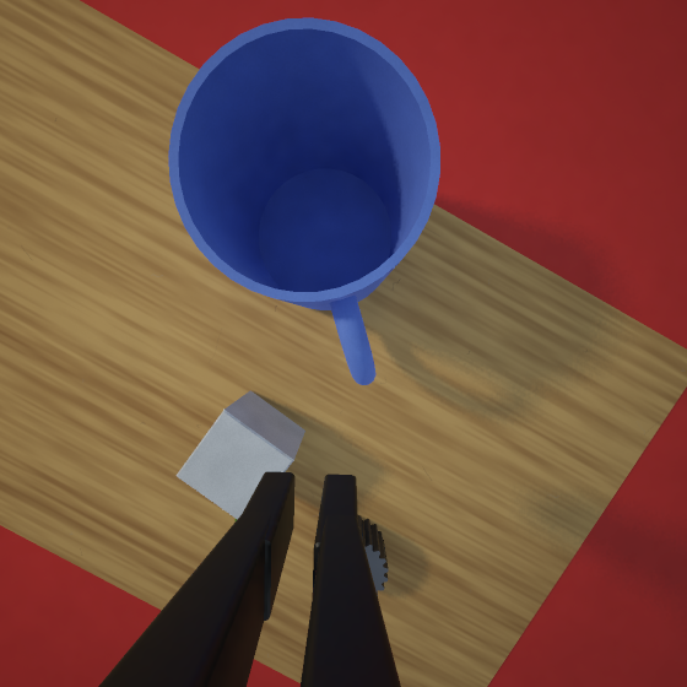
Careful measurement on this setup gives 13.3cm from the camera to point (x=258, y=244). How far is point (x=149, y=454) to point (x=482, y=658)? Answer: 18.8cm.
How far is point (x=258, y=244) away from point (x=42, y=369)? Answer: 11.6cm.
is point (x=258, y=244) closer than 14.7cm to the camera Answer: Yep.
